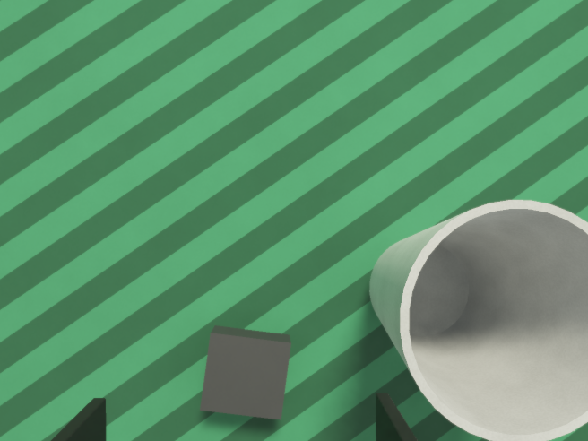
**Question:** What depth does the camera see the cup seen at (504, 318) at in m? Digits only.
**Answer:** 0.246

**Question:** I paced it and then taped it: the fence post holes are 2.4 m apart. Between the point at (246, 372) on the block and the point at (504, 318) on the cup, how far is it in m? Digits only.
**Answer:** 0.127

